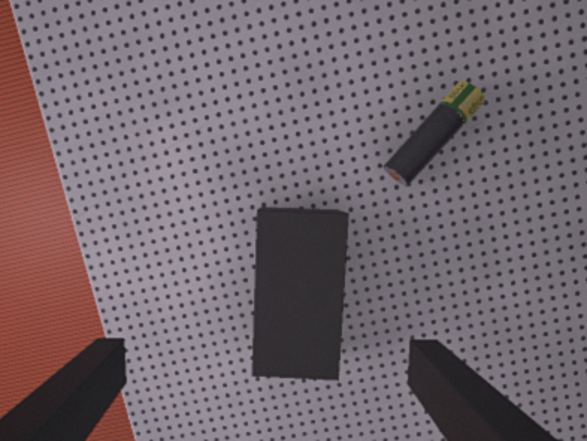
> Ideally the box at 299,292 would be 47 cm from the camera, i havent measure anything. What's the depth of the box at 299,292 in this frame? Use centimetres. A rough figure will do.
23 cm
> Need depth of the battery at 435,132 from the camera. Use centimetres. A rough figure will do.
25 cm
